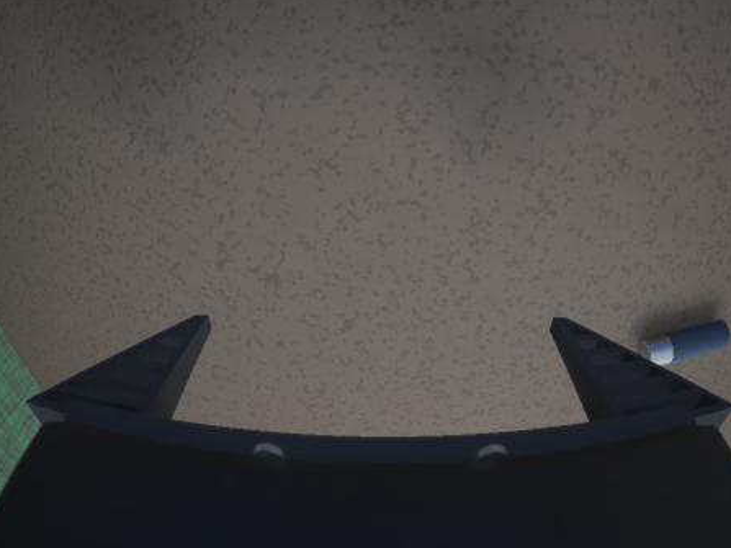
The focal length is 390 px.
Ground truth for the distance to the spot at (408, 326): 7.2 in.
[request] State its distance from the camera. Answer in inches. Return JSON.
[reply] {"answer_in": 7.2}
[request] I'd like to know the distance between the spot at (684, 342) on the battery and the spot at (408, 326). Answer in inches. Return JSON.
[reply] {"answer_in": 5.9}
